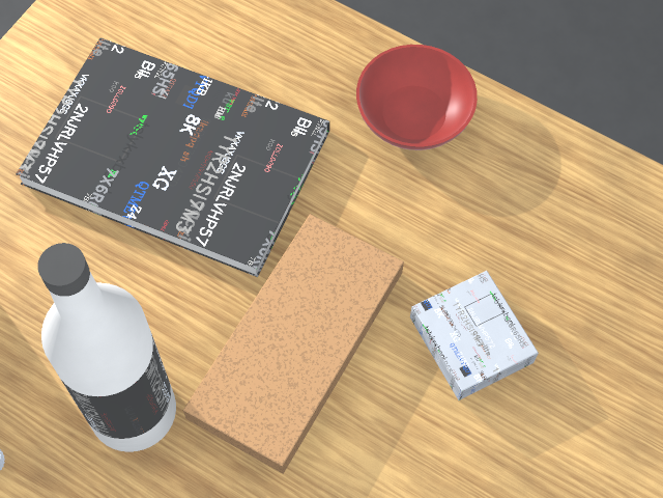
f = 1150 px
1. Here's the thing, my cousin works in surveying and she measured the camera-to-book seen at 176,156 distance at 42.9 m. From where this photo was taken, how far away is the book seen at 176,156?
About 42.9 in, going by the photo. Is 42.9 m a typo?
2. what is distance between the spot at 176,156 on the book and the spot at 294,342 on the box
That's roughly 8.8 in.
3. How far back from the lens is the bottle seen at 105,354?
31.7 in.
